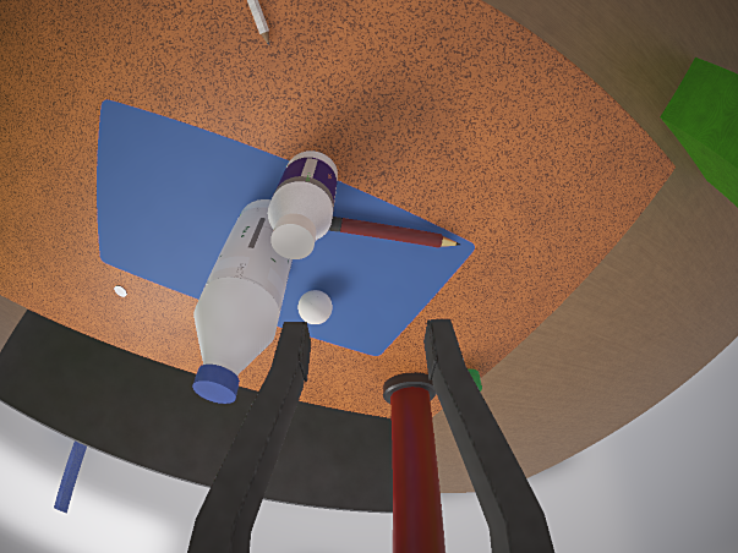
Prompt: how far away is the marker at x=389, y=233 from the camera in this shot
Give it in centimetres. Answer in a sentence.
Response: The marker at x=389, y=233 is at a depth of 34 cm.

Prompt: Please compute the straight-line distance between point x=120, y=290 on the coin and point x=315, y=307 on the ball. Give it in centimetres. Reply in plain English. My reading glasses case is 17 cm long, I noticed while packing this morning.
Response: Straight-line distance, point x=120, y=290 on the coin to point x=315, y=307 on the ball: 29 cm.

